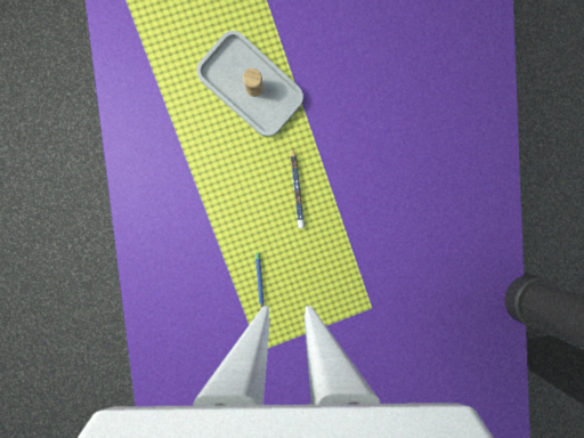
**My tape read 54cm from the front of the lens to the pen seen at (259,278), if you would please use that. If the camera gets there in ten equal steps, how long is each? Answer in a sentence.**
That comes to 5.4cm.

